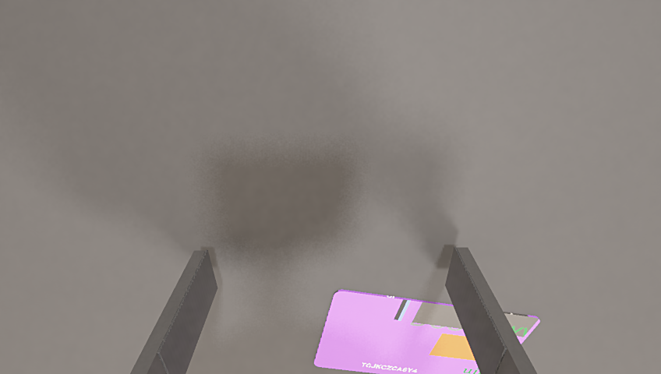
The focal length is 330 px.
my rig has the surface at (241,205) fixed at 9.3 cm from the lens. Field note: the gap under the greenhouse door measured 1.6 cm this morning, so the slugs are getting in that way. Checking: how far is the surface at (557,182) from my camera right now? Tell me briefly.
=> Depth: 8.8 cm.
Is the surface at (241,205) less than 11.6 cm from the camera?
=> Yes
